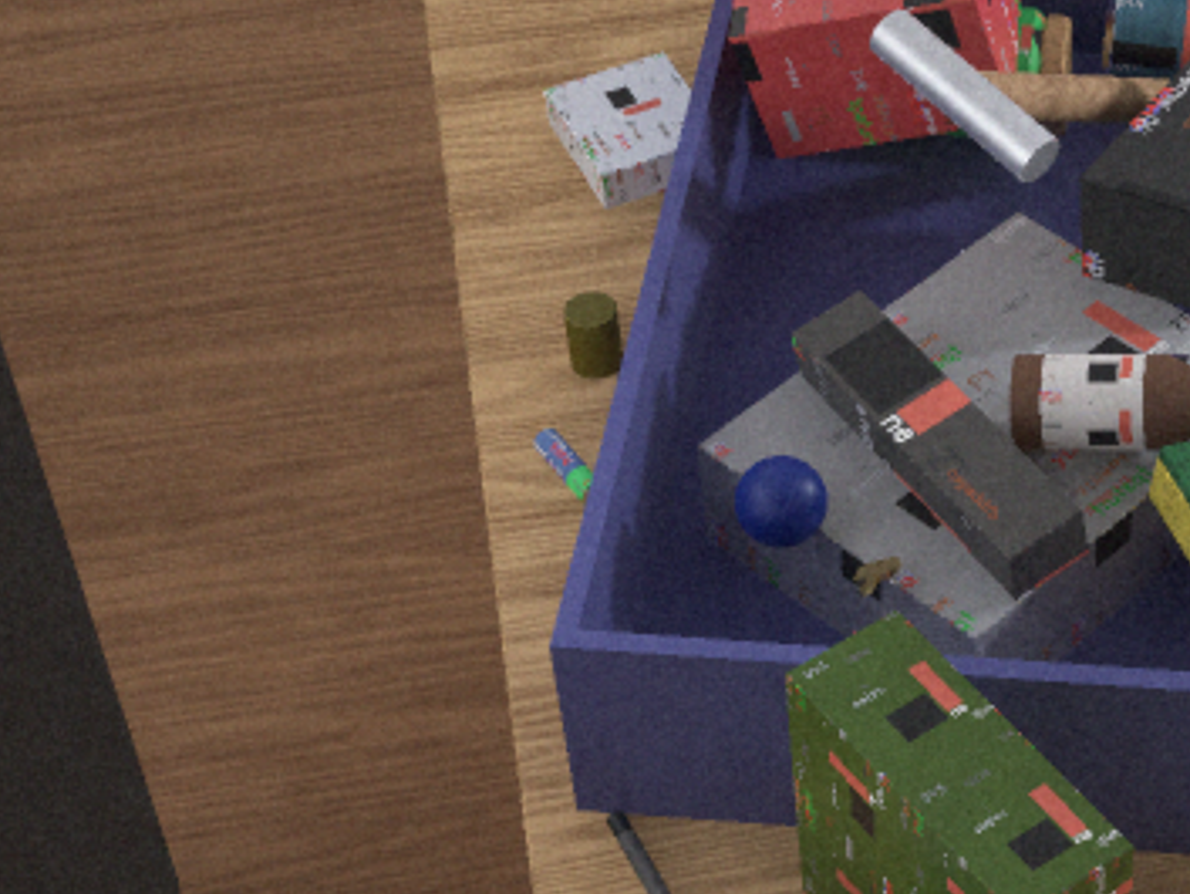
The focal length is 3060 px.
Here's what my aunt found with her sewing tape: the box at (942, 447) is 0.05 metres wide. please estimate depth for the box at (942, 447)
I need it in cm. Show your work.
True size = 5.0 cm (from the question)
Opposite edges: (902, 480), (976, 406)
Size in the image = √((976 - 902)² + (480 - 406)²) = 105 px
Depth = focal length · true size / size in the image = 3060 · 5.0 / 105 = 145.7 cm
